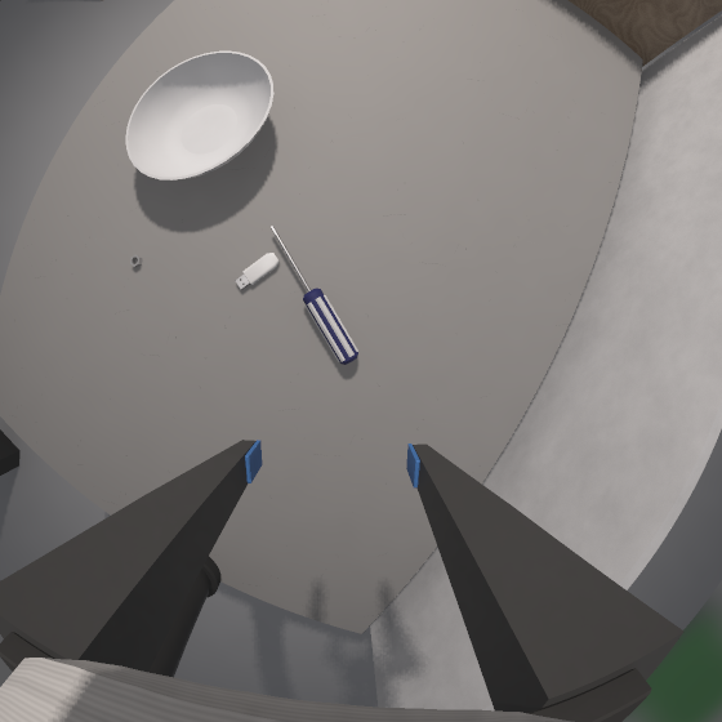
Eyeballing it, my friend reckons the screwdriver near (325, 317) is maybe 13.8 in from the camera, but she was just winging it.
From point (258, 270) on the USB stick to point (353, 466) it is 9.1 in.
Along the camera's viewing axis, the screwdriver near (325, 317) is 12.7 in out.
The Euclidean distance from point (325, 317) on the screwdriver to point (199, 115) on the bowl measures 11.7 in.
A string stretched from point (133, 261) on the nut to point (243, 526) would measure 13.5 in.
